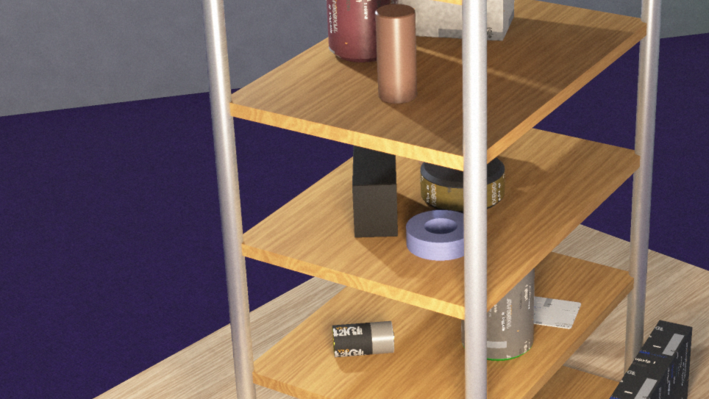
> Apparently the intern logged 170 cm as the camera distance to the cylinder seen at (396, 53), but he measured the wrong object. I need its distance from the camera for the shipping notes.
142 cm
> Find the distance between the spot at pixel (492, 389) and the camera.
155 cm
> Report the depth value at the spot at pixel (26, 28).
476 cm
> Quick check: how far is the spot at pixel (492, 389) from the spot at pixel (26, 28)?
348 cm
